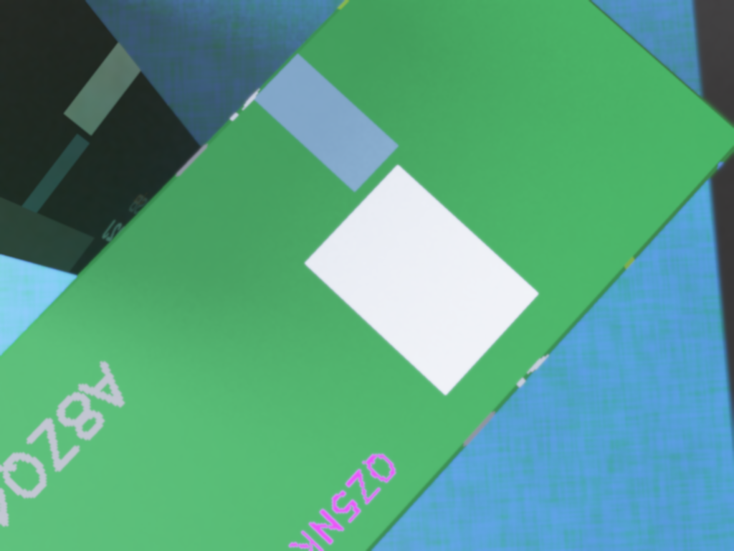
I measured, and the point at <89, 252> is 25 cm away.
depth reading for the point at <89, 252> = 25 cm
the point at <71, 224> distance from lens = 23 cm
